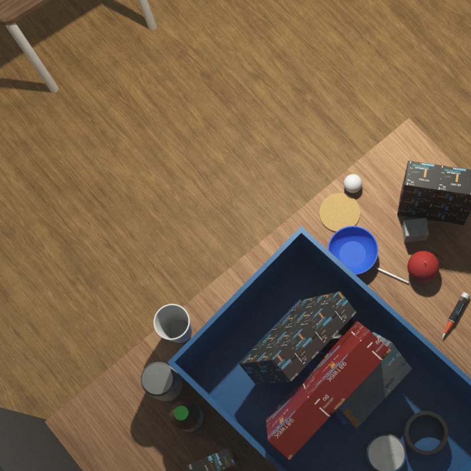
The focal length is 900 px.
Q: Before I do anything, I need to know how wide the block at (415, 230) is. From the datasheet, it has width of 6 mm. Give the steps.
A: 6 mm can't be right, so I'll go by the picture.
Distance from the camera: about 200.6 cm
Endpoints: (402, 231), (427, 228)
Apparent size = sqrt((427 - 402)^2 + (231 - 228)^2) = 25 px
Physical size = distance from the camera * apparent size / focal length = 200.6 * 25 / 900 = 5.6 cm
